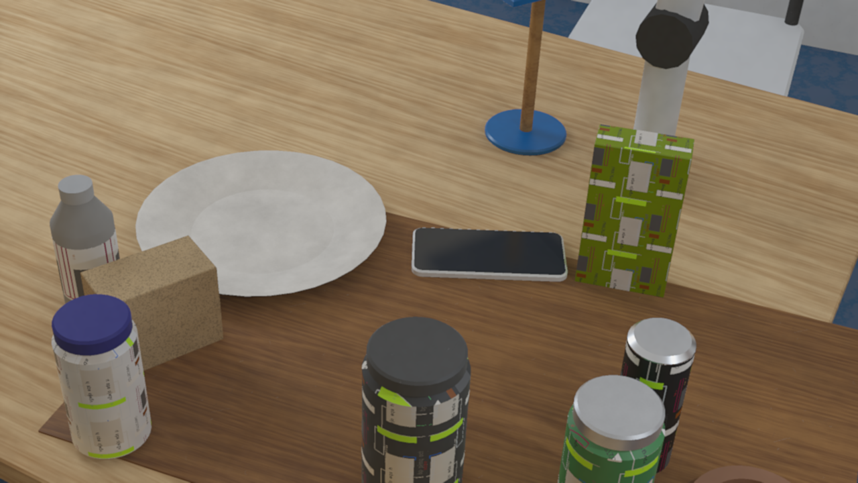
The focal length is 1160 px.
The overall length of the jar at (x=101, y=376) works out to 13.8 centimeters.
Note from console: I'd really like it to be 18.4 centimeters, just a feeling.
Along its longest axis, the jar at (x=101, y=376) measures 13.8 centimeters.
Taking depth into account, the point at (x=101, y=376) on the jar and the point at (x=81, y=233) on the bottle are 19.8 centimeters apart.
